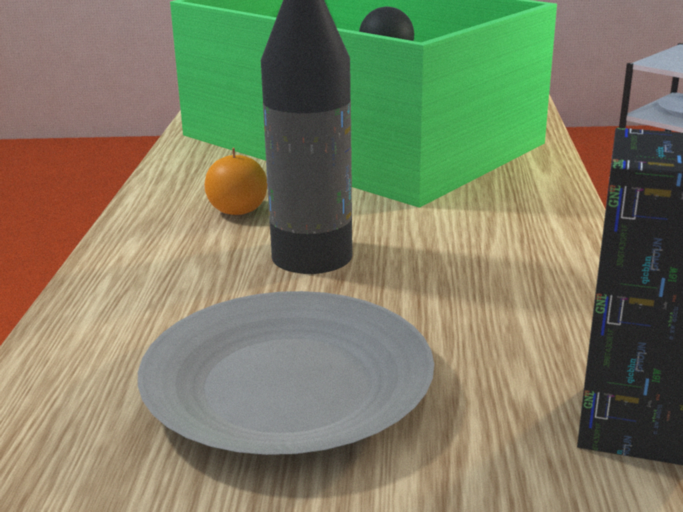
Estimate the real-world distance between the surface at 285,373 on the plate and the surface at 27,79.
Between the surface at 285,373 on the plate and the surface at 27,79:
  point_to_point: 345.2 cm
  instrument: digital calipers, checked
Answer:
345.2 cm
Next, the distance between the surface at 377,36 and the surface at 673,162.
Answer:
46.4 cm
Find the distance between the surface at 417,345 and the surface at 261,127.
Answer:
48 cm
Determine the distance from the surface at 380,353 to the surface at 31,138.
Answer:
353 cm
